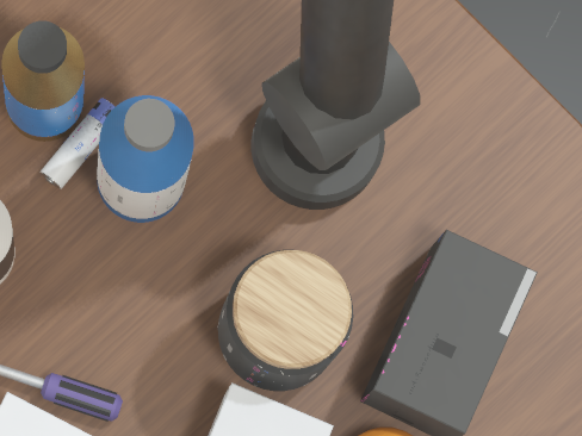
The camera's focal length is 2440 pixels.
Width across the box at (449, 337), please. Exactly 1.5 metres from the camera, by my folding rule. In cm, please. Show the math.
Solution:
Depth = 150.0 cm (from the question)
Endpoints: (399, 314), (498, 359)
Size in pixels = sqrt((498 - 399)^2 + (359 - 314)^2) = 109 px
Real size = depth * size in pixels / focal length = 150.0 * 109 / 2440 = 6.7 cm
